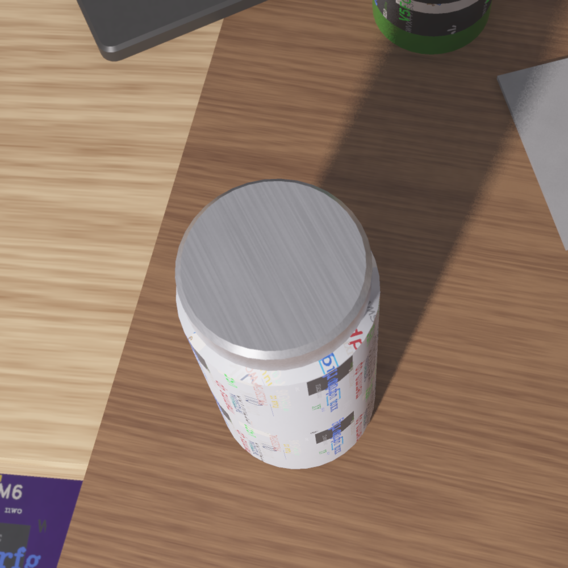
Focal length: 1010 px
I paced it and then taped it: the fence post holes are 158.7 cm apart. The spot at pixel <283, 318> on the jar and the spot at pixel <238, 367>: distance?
The Euclidean distance from the spot at pixel <283, 318> on the jar to the spot at pixel <238, 367> measures 2.5 cm.
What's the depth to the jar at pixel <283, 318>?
In camera coordinates, the jar at pixel <283, 318> has a depth of 30.8 cm.
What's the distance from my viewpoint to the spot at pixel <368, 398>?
The spot at pixel <368, 398> sits 39.8 cm from the camera.
